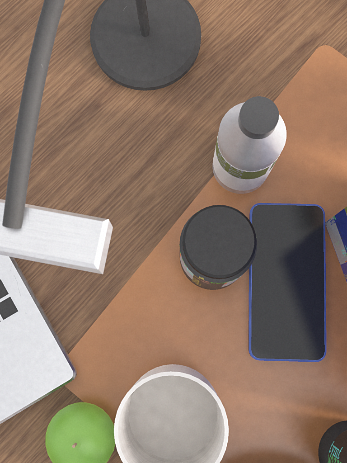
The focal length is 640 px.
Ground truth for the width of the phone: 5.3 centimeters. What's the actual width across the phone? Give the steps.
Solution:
Real span ≈ 5.3 cm (from the question)
No estimate is needed, so the answer is 5.3 cm.
